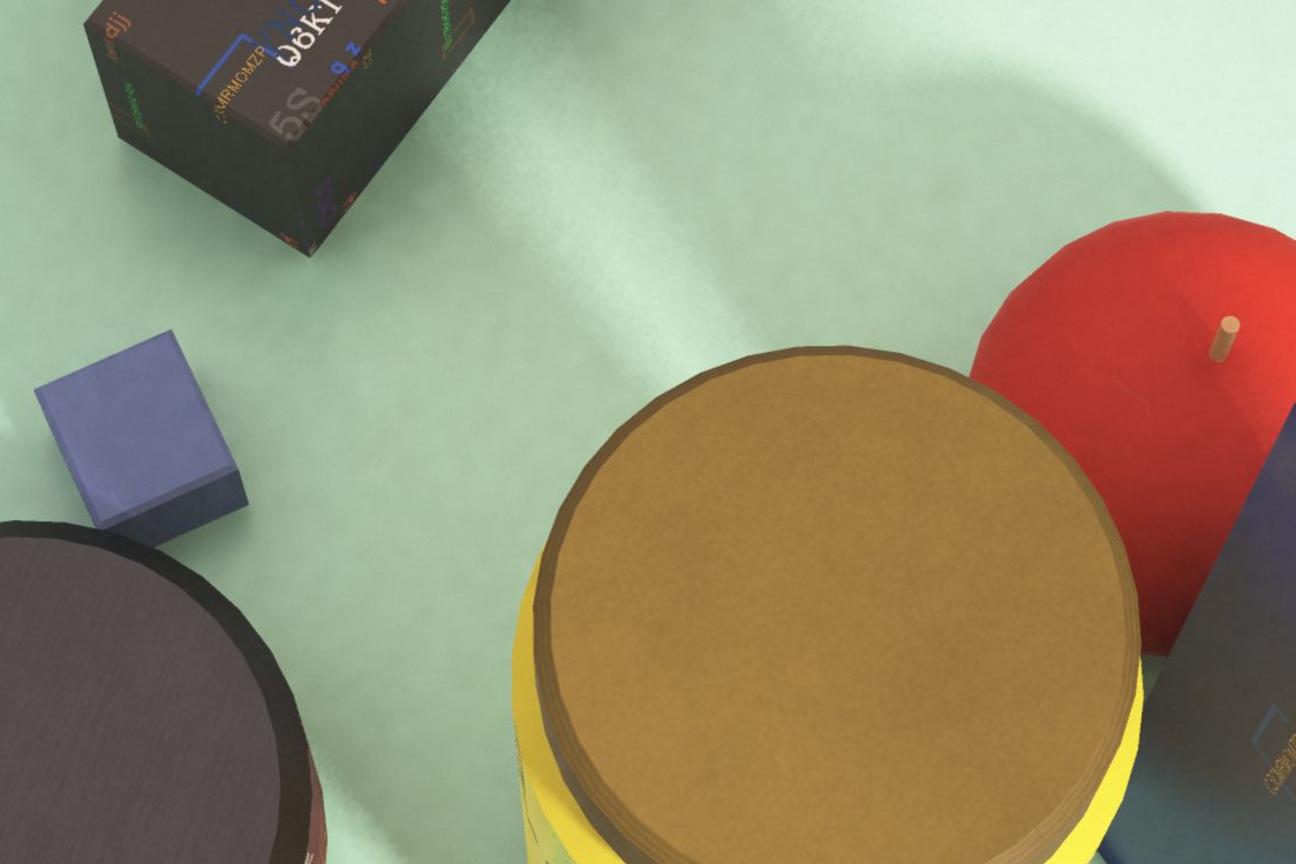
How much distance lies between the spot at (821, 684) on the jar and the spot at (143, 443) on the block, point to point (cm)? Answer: 17.5 cm
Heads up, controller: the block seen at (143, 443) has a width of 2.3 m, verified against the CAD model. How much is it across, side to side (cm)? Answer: I think there's been a mix-up: it looks like 2.3 cm, not 2.3 m.
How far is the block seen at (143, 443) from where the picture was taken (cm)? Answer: 50.3 cm
